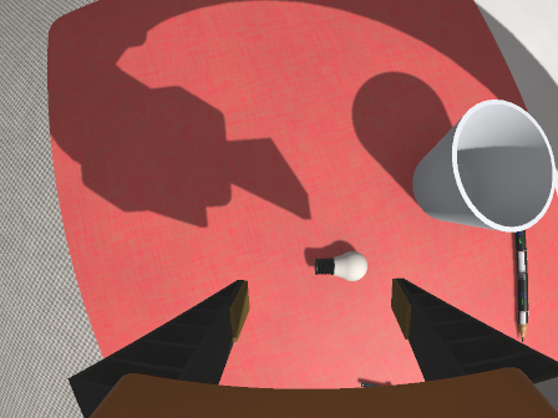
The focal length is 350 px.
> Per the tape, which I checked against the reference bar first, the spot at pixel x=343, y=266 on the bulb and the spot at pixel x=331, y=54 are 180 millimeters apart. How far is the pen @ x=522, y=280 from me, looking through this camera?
262 millimeters
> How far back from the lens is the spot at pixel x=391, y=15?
289 millimeters
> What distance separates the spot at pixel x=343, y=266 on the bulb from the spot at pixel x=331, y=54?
180 millimeters
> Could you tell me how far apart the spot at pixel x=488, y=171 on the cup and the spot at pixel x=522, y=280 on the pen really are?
110 millimeters
